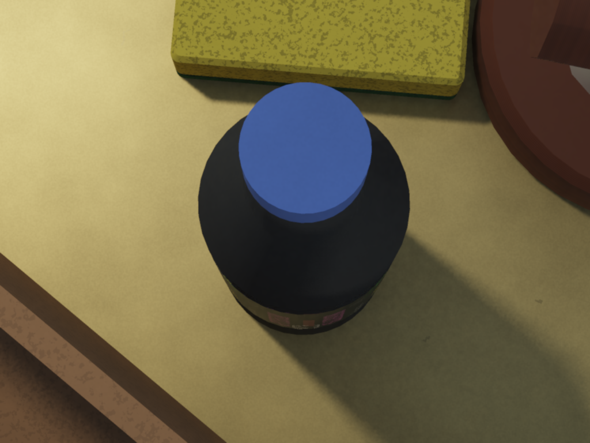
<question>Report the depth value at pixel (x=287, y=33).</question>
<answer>57.4 centimetres</answer>
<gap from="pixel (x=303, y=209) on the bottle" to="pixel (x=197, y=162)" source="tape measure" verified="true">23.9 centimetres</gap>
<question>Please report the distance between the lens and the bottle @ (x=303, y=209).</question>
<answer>36.3 centimetres</answer>
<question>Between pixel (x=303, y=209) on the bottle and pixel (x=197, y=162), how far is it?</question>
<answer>23.9 centimetres</answer>
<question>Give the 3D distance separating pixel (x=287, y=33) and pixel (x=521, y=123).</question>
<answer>8.8 centimetres</answer>
